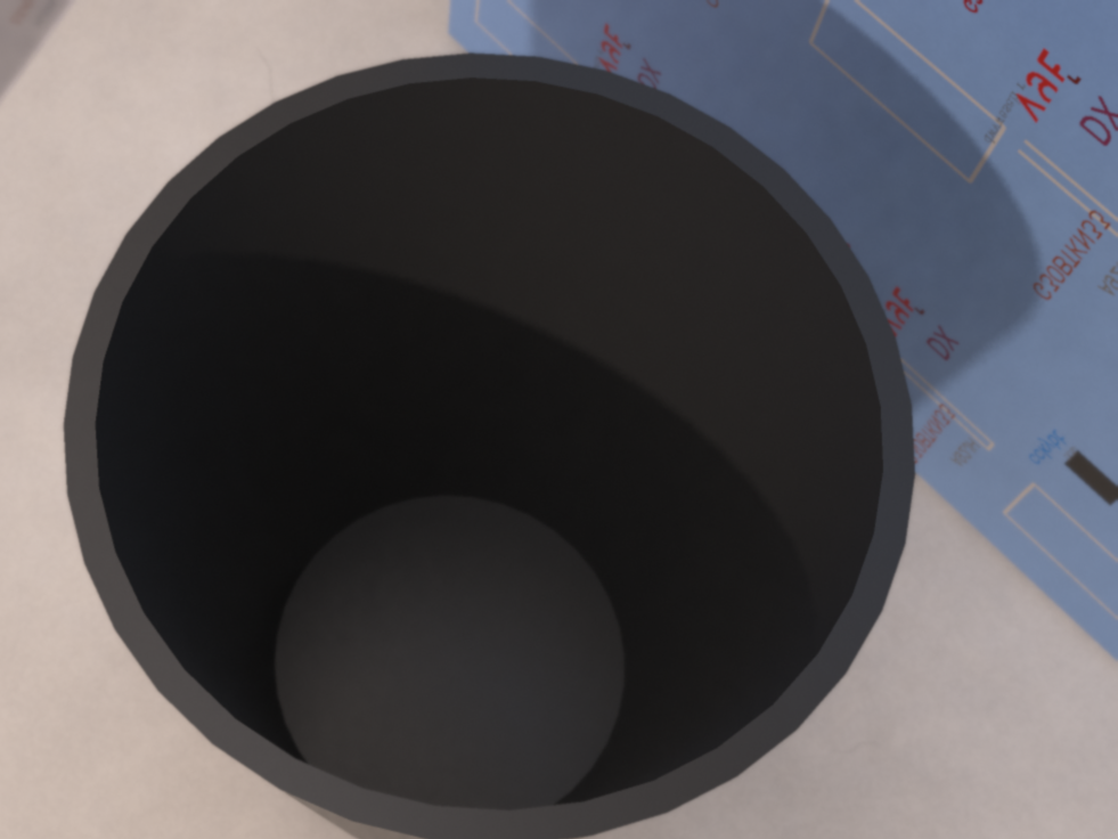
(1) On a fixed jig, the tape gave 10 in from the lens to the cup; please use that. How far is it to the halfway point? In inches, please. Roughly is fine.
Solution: 5 in
